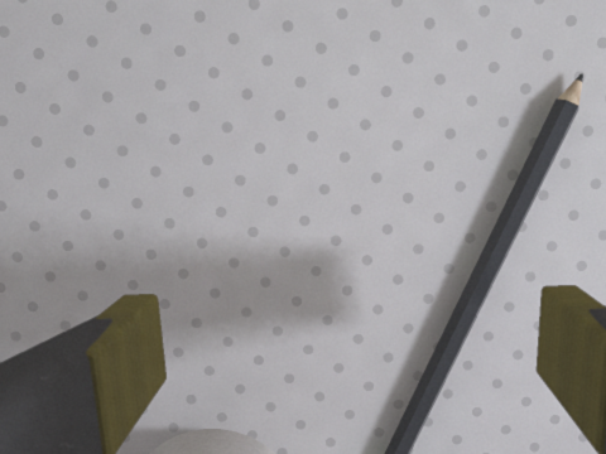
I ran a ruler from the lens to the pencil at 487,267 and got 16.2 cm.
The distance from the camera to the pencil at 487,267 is 16.2 cm.
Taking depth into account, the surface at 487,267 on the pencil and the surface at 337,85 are 7.9 cm apart.
